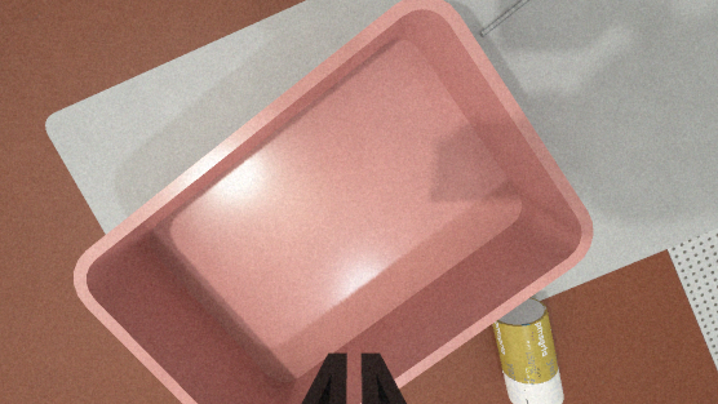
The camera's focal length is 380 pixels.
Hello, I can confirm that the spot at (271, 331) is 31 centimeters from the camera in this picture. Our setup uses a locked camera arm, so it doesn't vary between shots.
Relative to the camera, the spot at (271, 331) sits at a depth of 31 centimeters.
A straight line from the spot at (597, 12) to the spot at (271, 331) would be 34.4 centimeters long.
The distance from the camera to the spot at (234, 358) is 29.5 centimeters.
